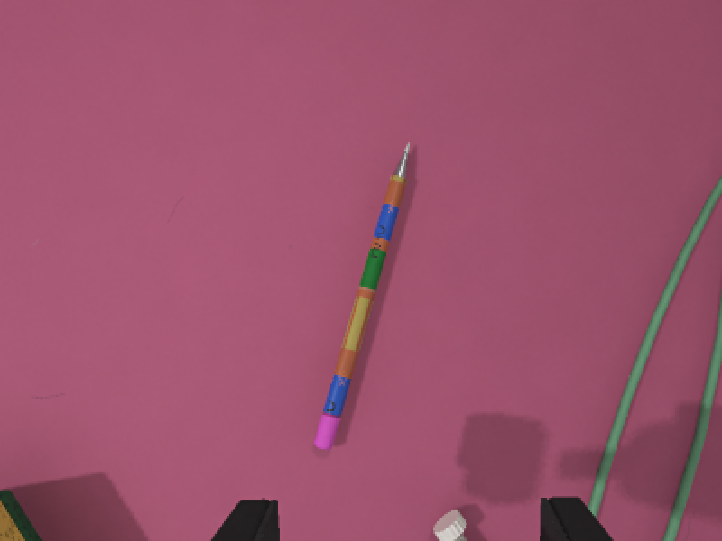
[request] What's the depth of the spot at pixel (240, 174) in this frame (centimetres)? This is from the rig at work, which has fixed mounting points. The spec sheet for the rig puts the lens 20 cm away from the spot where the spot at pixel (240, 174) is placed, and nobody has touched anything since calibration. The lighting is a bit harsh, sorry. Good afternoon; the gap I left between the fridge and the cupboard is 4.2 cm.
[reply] 20
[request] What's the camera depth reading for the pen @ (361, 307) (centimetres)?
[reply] 18.5
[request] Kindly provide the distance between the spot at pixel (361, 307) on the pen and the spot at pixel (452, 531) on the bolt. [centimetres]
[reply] 8.7
